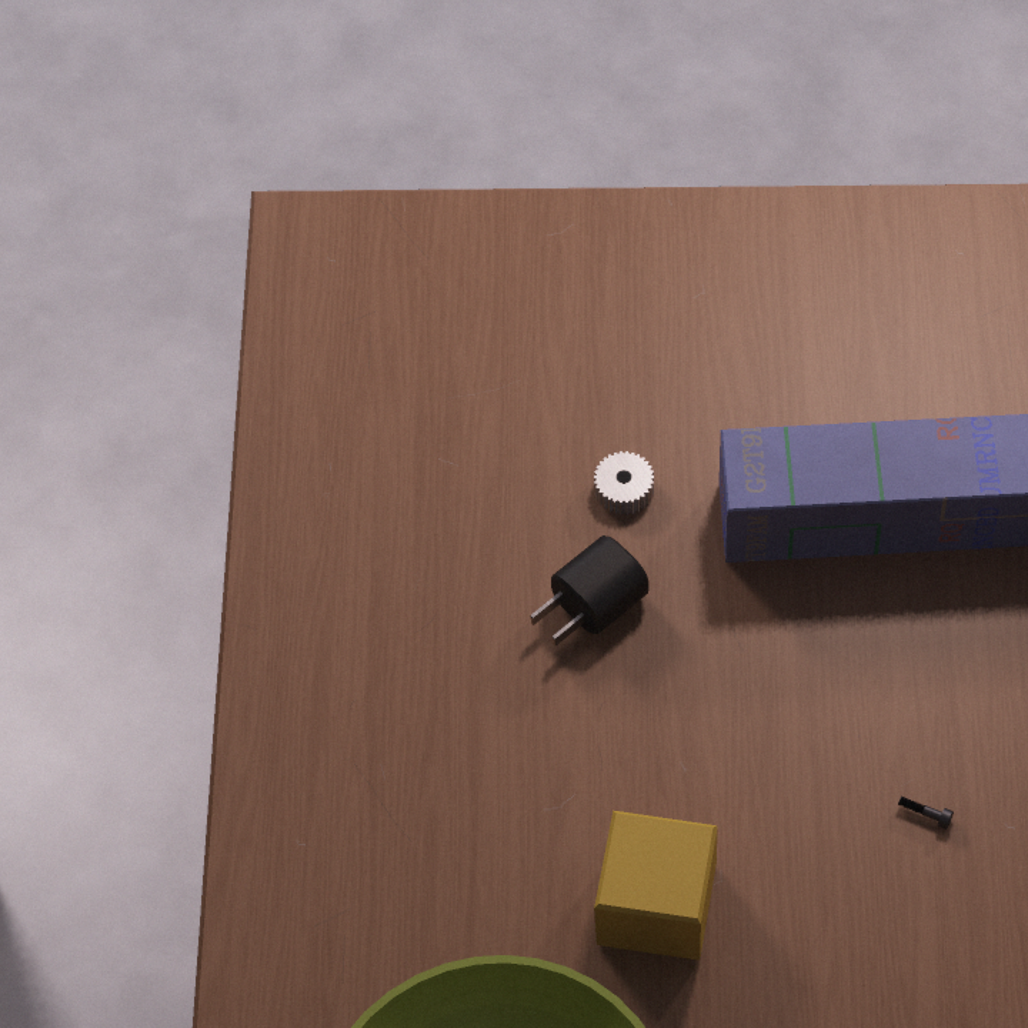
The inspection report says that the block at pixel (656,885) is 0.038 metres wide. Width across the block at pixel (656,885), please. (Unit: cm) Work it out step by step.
Actual size = 3.8 cm (as stated)
Answer: 3.8 cm
